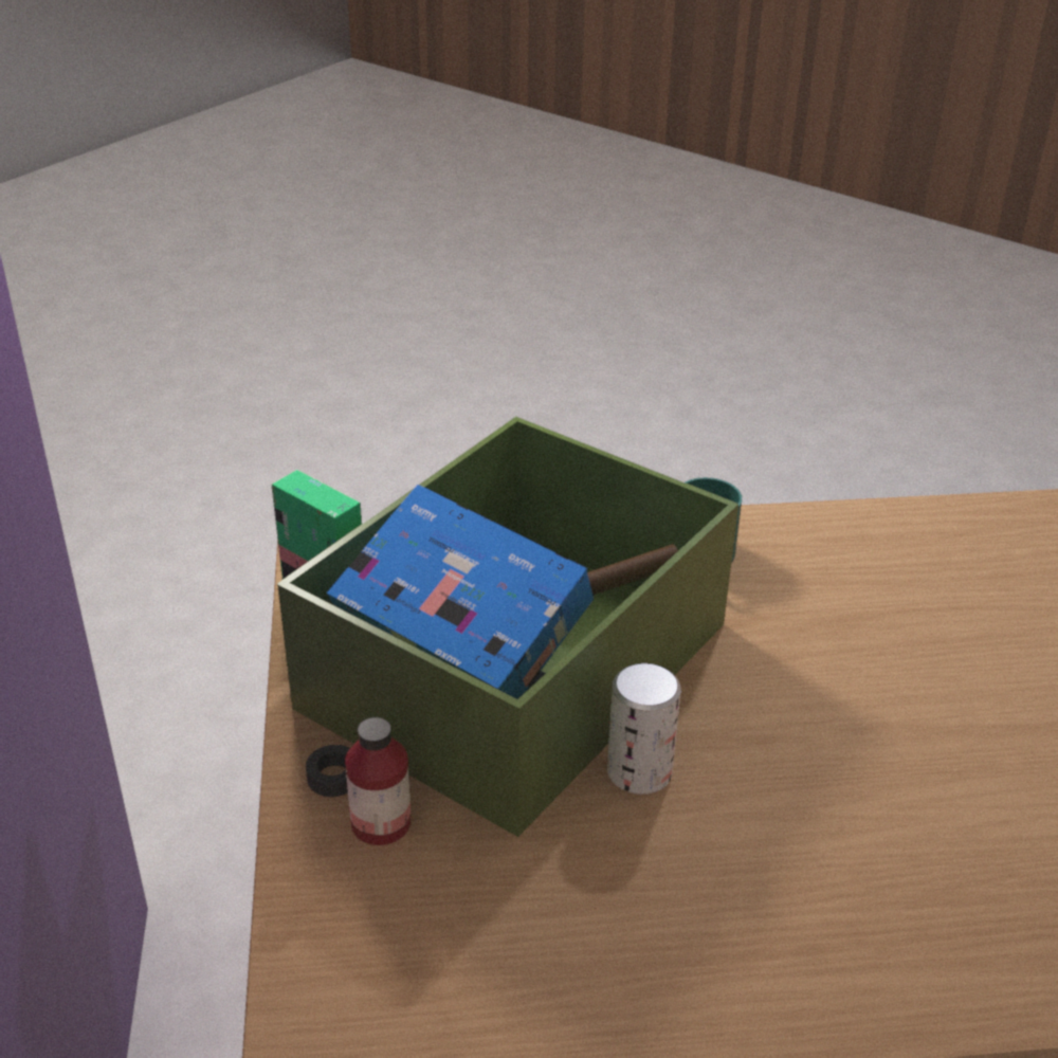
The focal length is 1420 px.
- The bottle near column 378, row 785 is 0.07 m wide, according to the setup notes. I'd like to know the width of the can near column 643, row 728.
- 0.08 m
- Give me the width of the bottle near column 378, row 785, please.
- 0.07 m
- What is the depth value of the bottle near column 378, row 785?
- That's 1.64 m.
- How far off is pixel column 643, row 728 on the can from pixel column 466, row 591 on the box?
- Straight line: 0.27 m.
